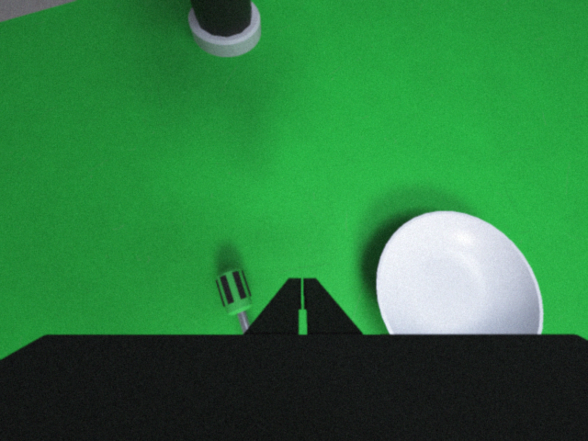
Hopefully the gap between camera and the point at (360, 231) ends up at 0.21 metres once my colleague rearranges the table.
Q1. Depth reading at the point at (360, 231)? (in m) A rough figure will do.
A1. 0.28

